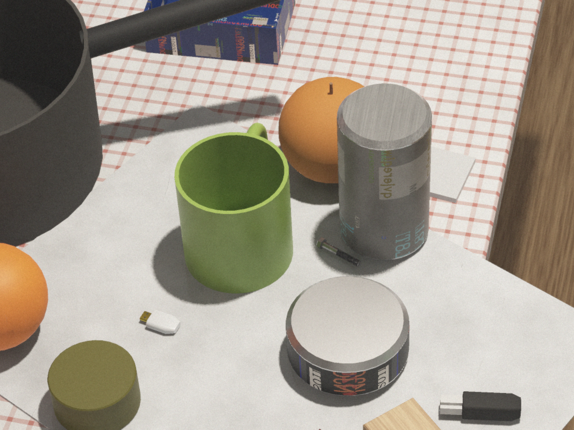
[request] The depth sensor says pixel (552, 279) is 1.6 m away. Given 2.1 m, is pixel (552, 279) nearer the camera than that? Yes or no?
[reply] yes
